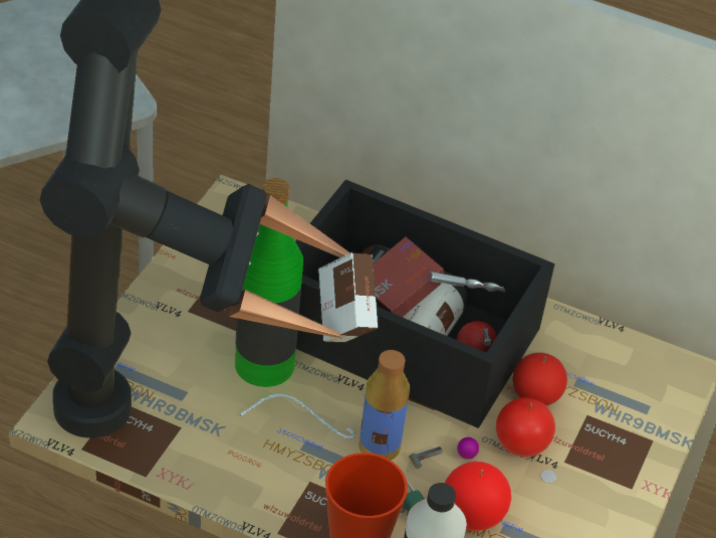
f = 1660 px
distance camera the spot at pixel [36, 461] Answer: Estimated at 2.98 m.
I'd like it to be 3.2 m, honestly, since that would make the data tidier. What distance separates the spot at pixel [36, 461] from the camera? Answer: Somewhere near 2.98 m.
